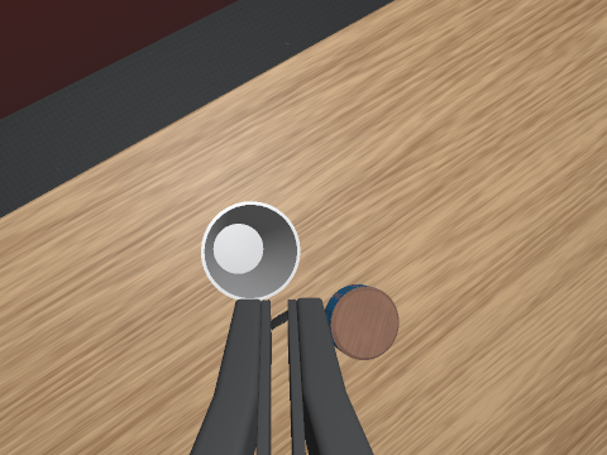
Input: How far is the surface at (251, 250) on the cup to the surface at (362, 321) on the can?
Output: approximately 15.1 centimetres
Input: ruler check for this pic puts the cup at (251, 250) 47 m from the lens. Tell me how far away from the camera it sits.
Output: I think there's been a mix-up: it looks like 47.2 centimetres, not 47 m.
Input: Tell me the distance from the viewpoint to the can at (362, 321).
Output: approximately 47.4 centimetres
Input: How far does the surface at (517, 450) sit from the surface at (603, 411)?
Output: approximately 15.1 centimetres
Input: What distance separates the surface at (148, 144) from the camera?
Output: approximately 44.8 centimetres
